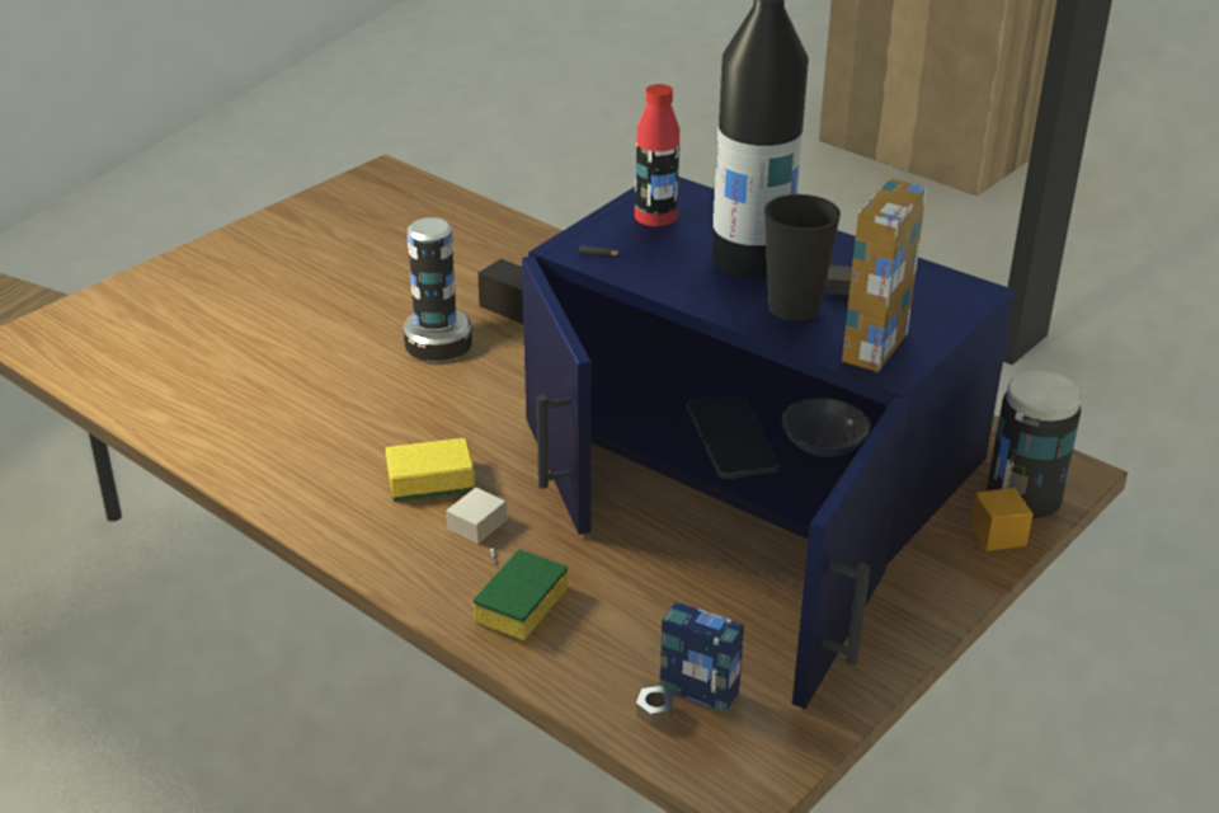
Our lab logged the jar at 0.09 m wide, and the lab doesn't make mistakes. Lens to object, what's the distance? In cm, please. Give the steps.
Real size = 9.0 cm (as stated)
Endpoints: (996, 435), (1071, 451)
Apparent size = sqrt((1071 - 996)^2 + (451 - 435)^2) = 77 px
Focal length ≈ 1610 px
Distance from the camera = focal length * real size / apparent size = 1610 * 9.0 / 77 = 188.2 cm
